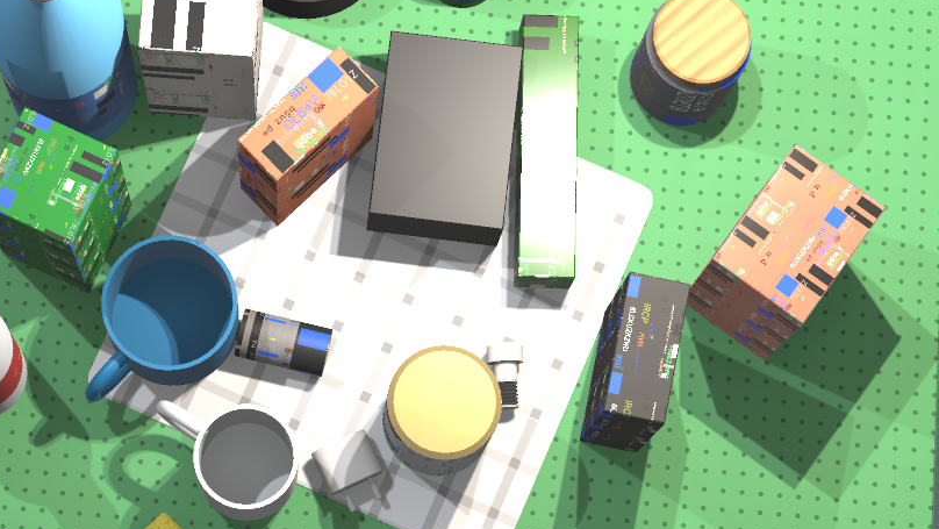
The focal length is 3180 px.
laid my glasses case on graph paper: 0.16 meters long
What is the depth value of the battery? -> Roughly 2.14 meters.
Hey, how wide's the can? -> I'd say 0.07 meters.
